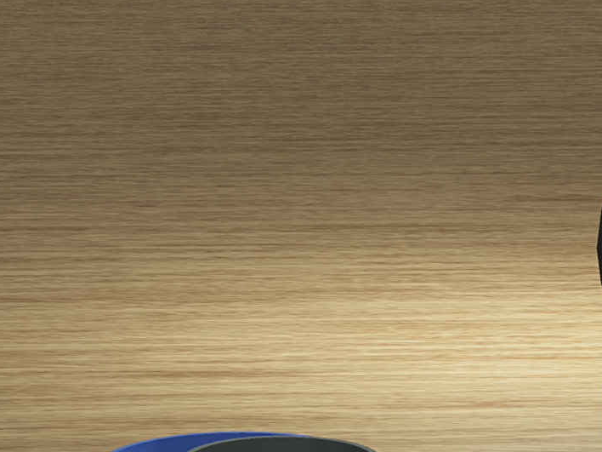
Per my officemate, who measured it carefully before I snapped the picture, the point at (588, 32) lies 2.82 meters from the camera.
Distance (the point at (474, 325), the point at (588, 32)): 1.28 meters
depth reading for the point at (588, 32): 2.82 meters
